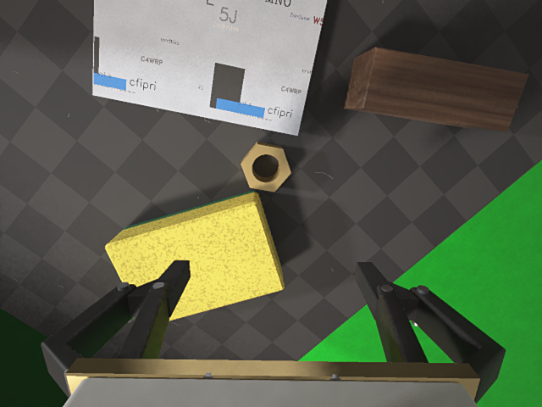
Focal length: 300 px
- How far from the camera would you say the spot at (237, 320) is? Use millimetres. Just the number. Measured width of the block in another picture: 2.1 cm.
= 273
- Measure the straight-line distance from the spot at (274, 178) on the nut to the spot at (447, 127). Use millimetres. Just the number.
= 139
